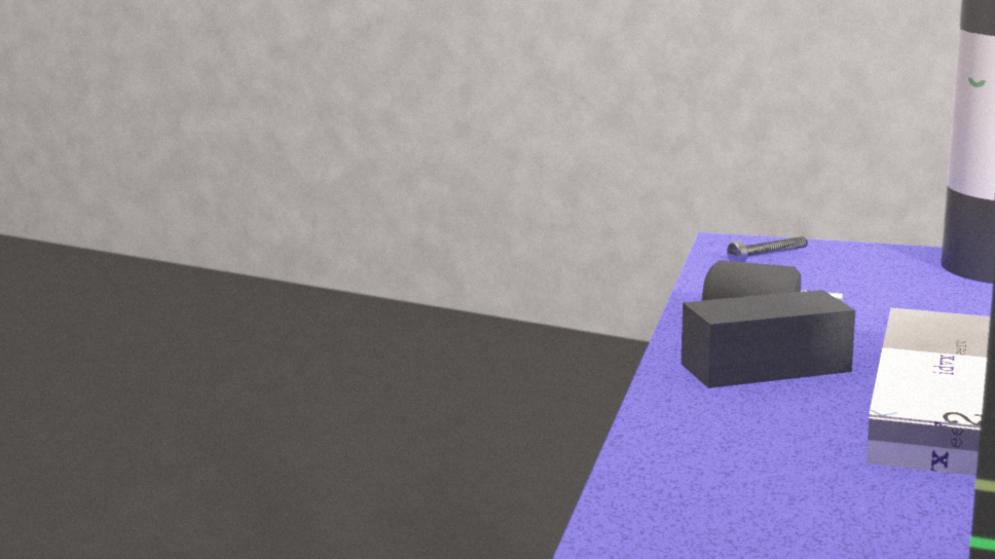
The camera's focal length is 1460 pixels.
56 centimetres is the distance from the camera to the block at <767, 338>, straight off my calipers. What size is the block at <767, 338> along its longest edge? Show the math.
Depth ≈ 56.0 cm (given)
Opposite edges: (682, 346), (853, 331)
Apparent span = √((853 − 682)² + (346 − 331)²) = 172 px
Physical span = depth × apparent span ÷ focal length = 56.0 × 172 ÷ 1460 = 6.6 cm
